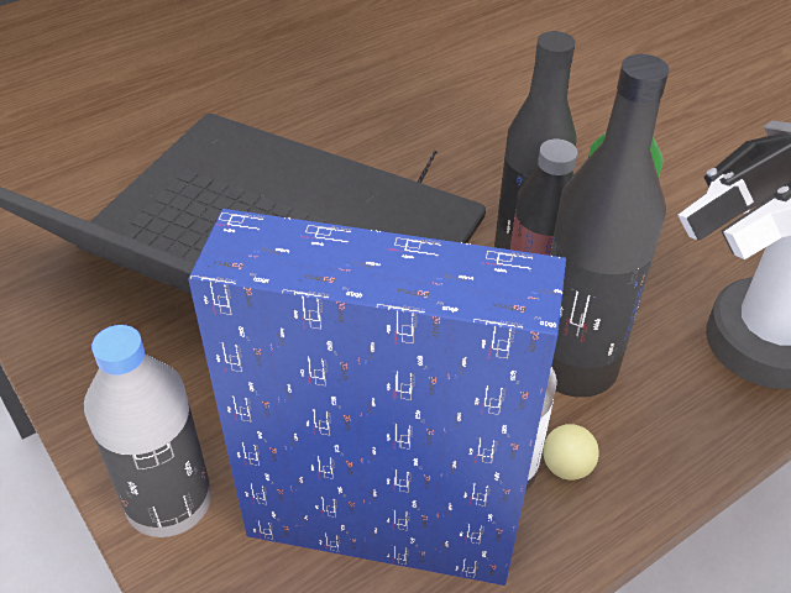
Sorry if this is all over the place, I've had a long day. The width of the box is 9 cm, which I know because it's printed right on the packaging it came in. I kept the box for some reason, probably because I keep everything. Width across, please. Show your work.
Physical size: about 9.0 cm, as given
Answer: 9.0 cm
